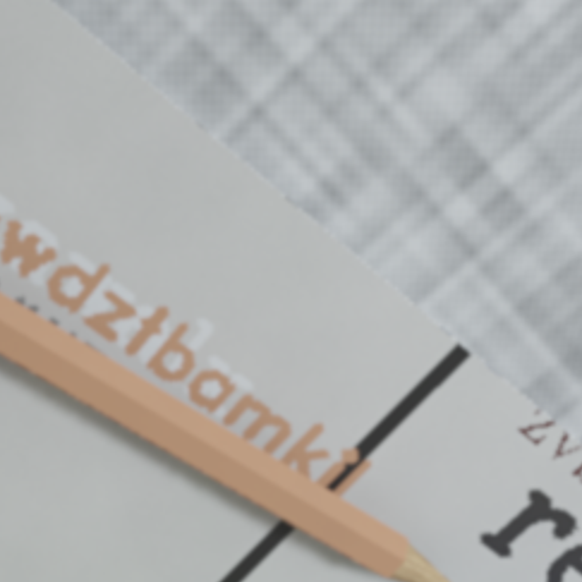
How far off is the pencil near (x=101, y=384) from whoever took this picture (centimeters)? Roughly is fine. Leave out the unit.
16
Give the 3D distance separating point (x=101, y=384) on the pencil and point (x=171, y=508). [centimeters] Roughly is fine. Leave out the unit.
4
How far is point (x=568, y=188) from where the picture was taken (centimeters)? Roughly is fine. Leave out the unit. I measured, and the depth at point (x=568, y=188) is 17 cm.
17
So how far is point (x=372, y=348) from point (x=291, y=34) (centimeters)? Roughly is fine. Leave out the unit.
6
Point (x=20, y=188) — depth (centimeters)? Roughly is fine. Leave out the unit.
16
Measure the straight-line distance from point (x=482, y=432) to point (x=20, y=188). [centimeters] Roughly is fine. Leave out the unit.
10
